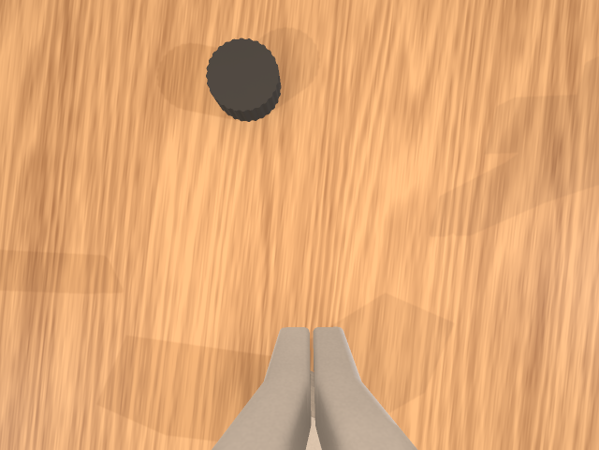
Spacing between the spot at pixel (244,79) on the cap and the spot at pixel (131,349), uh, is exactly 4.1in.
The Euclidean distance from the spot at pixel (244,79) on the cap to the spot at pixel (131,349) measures 4.1in.
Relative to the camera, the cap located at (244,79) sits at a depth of 3.9in.
